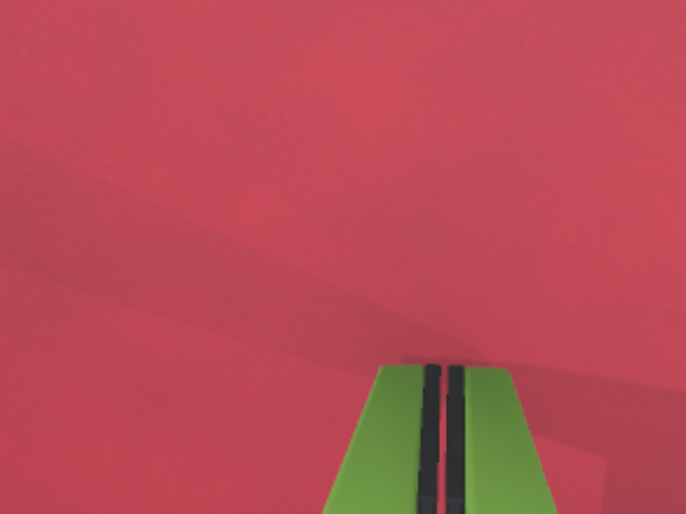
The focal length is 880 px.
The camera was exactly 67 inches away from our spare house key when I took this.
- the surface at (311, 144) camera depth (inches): 4
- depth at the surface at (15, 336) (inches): 4.9
